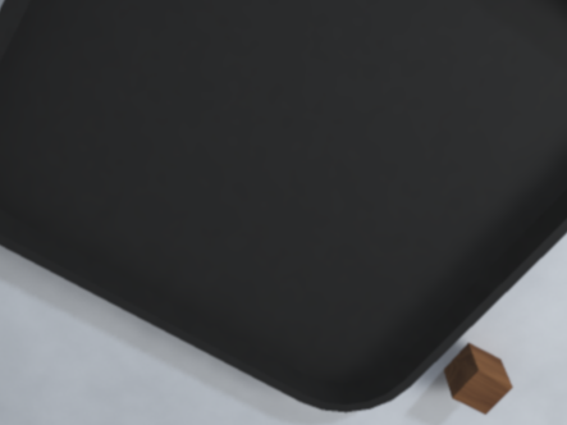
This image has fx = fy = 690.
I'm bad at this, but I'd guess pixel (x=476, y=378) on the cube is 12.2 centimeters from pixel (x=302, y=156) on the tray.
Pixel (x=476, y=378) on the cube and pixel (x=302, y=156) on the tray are 15.1 centimeters apart.
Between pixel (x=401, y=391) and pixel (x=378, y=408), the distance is 3.9 centimeters.
